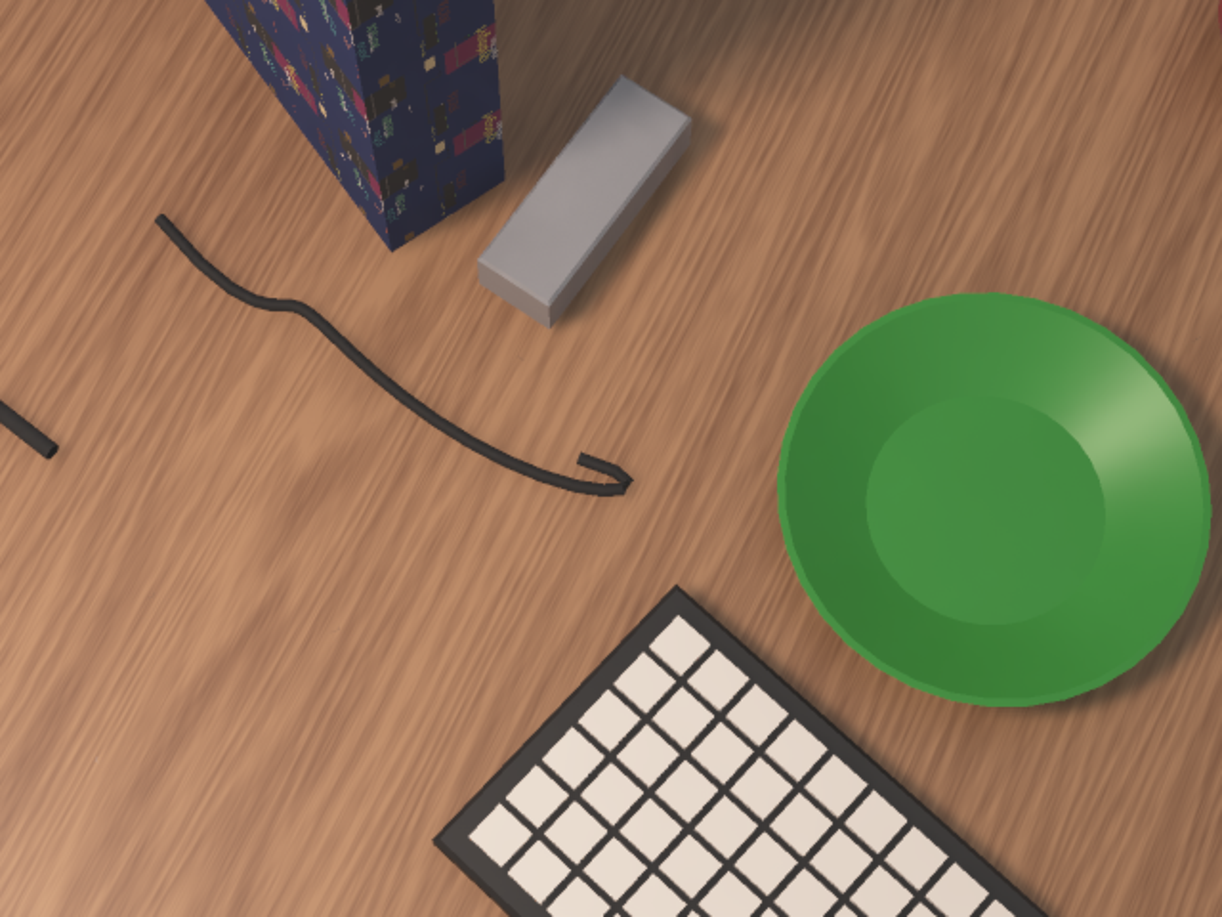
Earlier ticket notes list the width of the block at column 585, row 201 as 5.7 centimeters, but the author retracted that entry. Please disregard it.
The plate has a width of 16.1 centimeters.
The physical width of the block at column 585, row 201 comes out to 3.7 centimeters.
